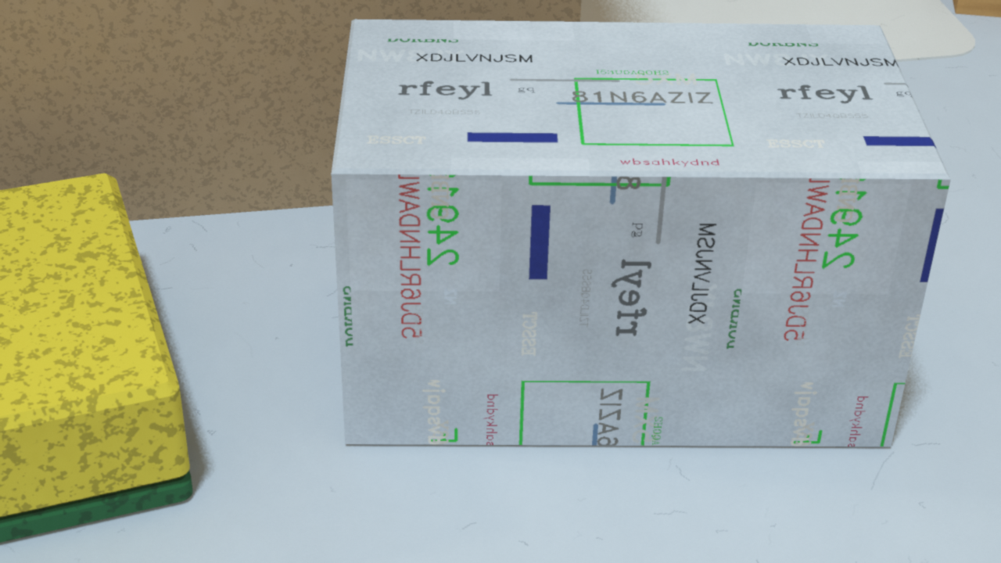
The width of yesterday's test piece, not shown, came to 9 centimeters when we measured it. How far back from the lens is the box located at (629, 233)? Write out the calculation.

True span: about 12.1 cm
Edge pixels: (334, 231), (937, 234)
Span in pixels = sqrt((937 - 334)^2 + (234 - 231)^2) = 603 px
Focal length: about 1570 px
Depth = focal length * true span / span in pixels = 1570 * 12.1 / 603 = 31.5 cm
